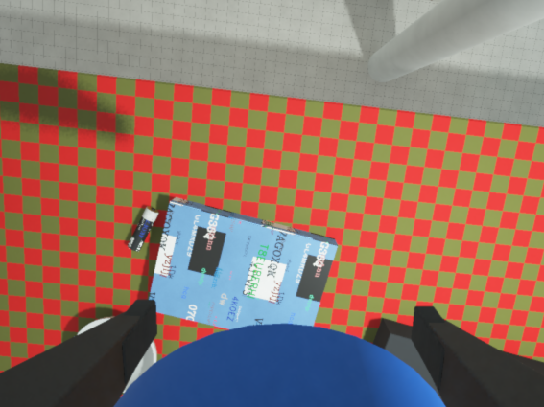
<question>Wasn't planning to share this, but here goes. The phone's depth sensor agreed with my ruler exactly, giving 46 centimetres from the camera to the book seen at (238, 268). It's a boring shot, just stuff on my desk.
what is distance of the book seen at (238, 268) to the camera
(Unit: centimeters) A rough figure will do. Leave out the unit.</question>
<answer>46</answer>
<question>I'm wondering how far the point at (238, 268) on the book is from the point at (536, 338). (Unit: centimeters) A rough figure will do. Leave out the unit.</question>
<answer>37</answer>
